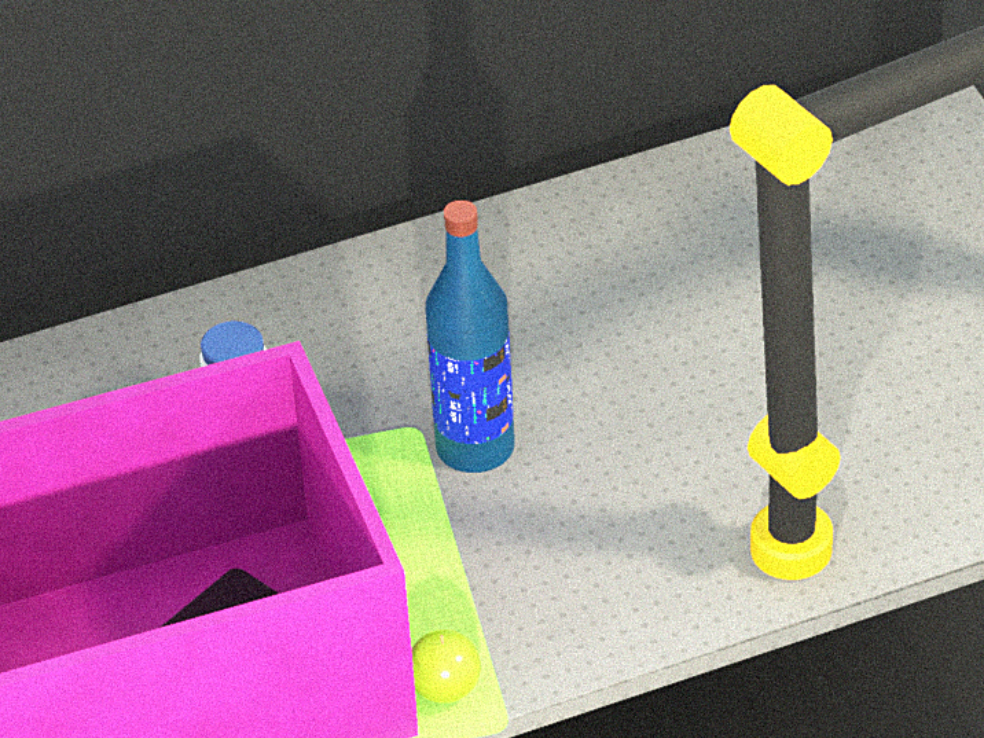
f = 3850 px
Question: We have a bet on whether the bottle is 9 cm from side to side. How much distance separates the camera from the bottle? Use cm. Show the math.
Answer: Actual size ~ 7.6 cm
Opposite edges: (427, 339), (509, 333)
Size in the image = sqrt((509 - 427)**2 + (339 - 333)**2) = 82 px
Distance from the camera = focal length * actual size / size in the image = 3850 * 7.6 / 82 = 356.8 cm
